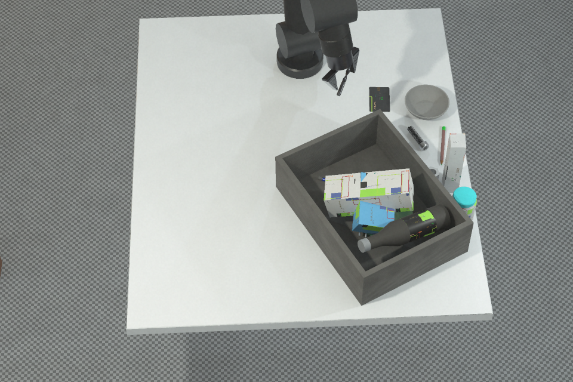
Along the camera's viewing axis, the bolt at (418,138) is 302 cm out.
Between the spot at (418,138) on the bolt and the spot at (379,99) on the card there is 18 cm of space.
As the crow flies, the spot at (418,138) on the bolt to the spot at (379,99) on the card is 18 cm.
